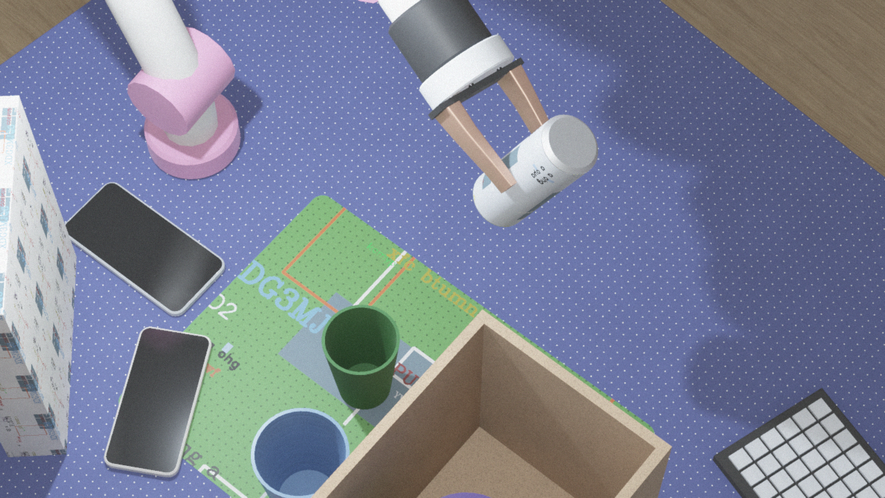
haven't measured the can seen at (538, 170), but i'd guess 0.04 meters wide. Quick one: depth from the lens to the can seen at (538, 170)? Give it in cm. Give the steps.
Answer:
Real size ~ 5.1 cm
Edge pixels: (515, 147), (554, 195)
Size in pixels = sqrt((554 - 515)**2 + (195 - 147)**2) = 62 px
Focal length ~ 1830 px
Depth = focal length * real size / size in pixels = 1830 * 5.1 / 62 = 150.5 cm
